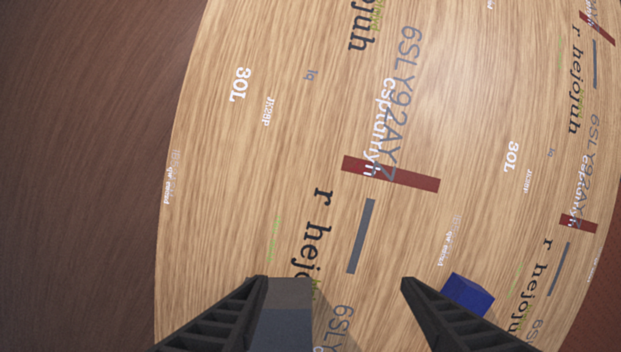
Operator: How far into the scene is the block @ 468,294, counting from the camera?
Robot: 0.161 m.
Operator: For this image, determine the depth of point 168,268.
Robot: 0.186 m.
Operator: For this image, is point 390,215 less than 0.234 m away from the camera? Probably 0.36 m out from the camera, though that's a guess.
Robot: Yes.
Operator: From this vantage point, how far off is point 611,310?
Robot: 0.19 m.
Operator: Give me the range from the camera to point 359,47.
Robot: 0.17 m.
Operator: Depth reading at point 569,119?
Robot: 0.171 m.
